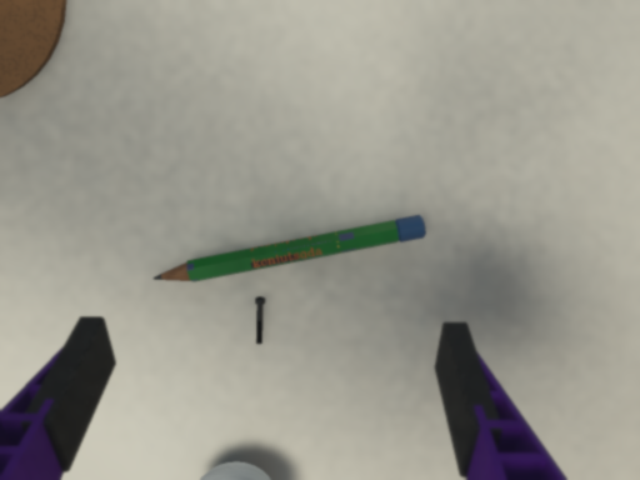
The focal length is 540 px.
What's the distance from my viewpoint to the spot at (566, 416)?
Measured from the camera, the spot at (566, 416) is 25.9 centimetres away.
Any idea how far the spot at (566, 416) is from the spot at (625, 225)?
In the real scene, the spot at (566, 416) and the spot at (625, 225) are separated by 9.6 centimetres, point to point.
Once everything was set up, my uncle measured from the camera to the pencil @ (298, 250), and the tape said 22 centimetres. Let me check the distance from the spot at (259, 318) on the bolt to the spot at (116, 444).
Between the spot at (259, 318) on the bolt and the spot at (116, 444), the distance is 9.7 centimetres.
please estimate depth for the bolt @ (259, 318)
The range from the camera to the bolt @ (259, 318) is 23.5 centimetres.
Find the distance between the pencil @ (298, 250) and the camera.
In camera coordinates, the pencil @ (298, 250) has a depth of 22 centimetres.
